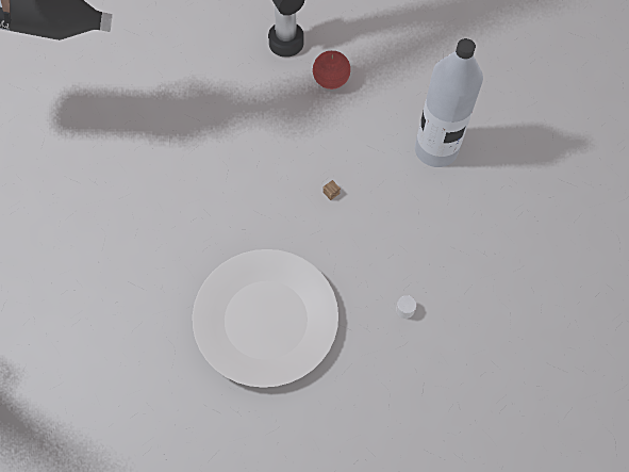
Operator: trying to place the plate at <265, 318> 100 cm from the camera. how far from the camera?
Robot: 137 cm
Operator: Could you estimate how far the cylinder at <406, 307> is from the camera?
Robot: 136 cm
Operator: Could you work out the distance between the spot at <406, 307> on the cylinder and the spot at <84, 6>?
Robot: 75 cm
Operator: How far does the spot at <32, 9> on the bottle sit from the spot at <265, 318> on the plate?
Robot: 64 cm
